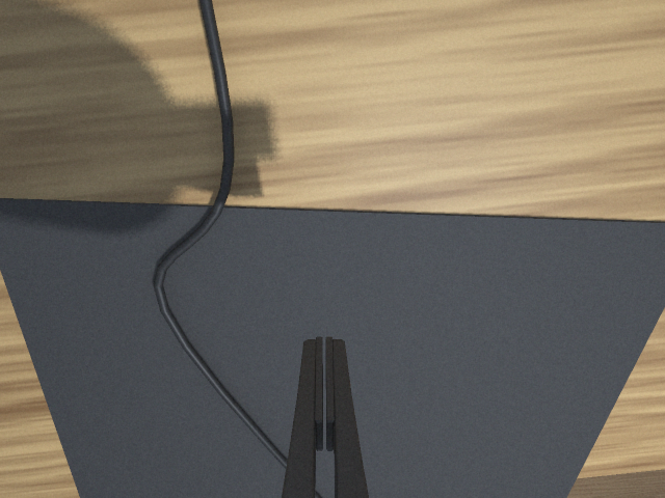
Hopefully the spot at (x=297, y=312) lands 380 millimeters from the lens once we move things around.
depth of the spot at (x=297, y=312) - 211 millimeters
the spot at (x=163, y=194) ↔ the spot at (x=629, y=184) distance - 205 millimeters
